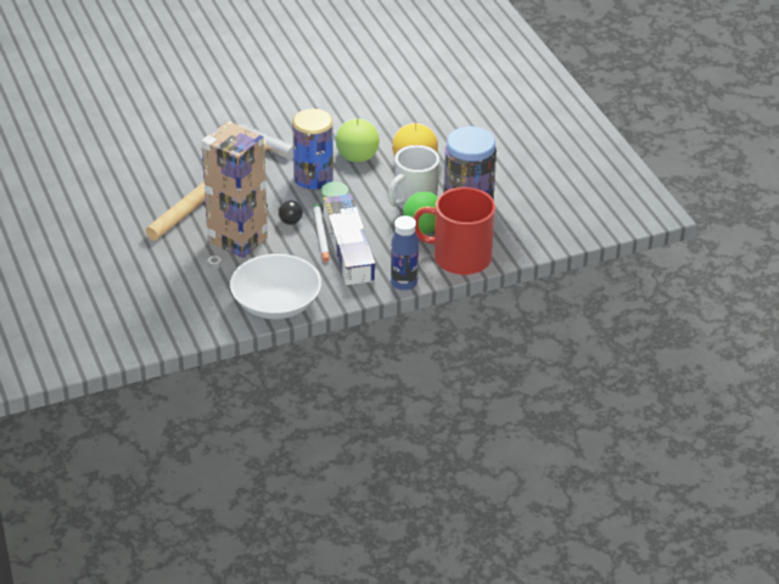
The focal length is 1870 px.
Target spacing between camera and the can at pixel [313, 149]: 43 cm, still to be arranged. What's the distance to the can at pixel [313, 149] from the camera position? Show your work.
True size ≈ 6.3 cm
Endpoints: (293, 149), (332, 149)
Size in the image = 332 - 293 = 39 px
Depth = focal length · true size / size in the image = 1870 · 6.3 / 39 = 302.1 cm
